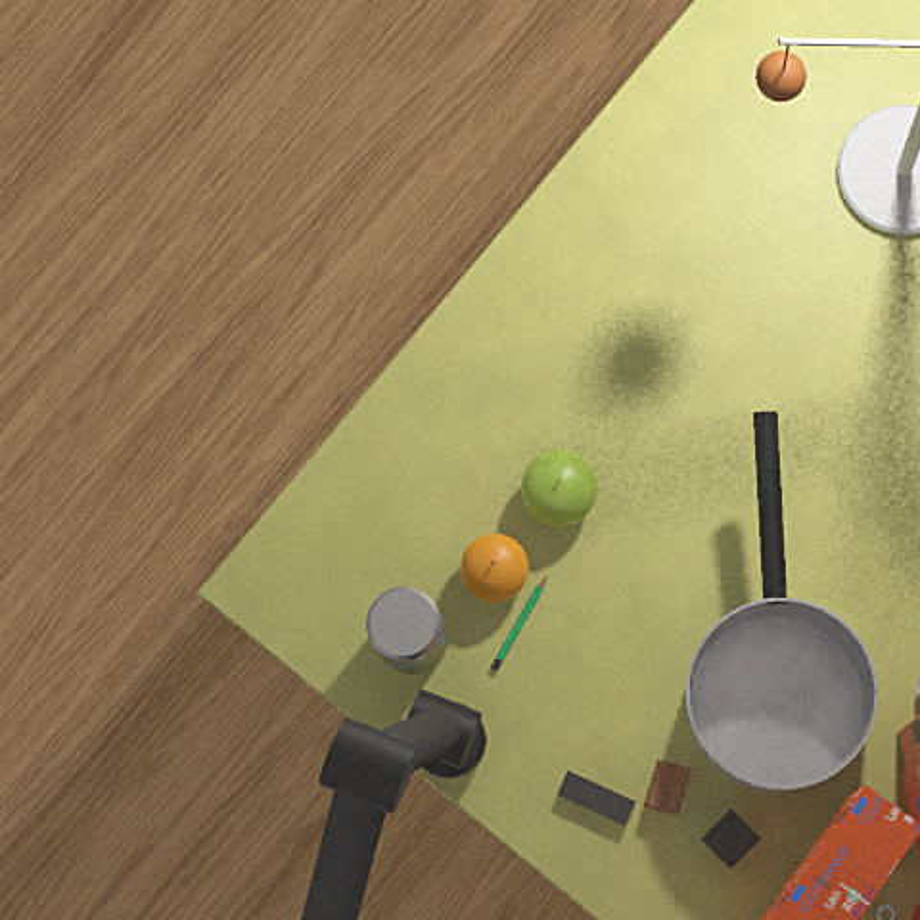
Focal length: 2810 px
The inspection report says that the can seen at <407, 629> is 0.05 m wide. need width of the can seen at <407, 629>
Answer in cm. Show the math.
Physical span = 5.0 cm (your figure)
So the width is 5.0 cm.
